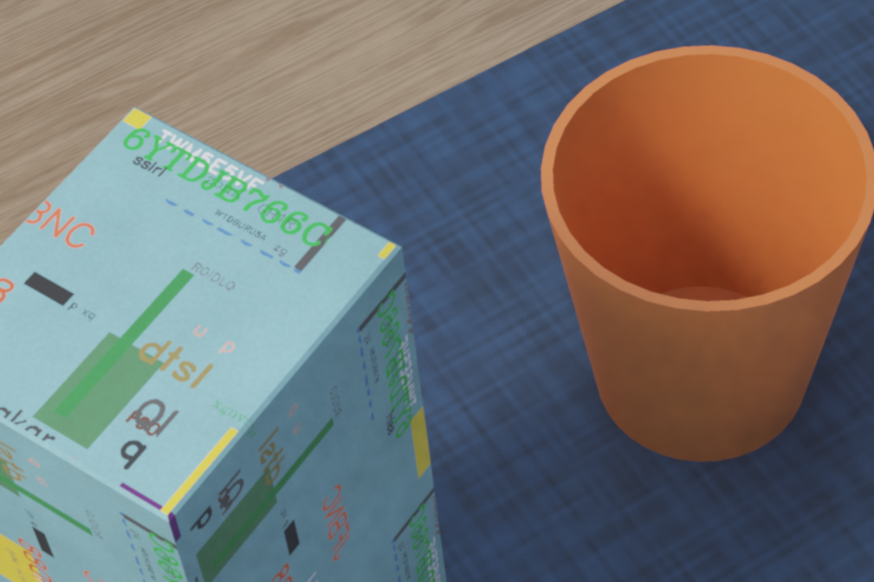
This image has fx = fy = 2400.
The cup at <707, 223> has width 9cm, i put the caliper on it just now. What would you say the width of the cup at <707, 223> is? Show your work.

Real size ≈ 9.0 cm (your figure)
No estimate is needed, so the answer is 9.0 cm.
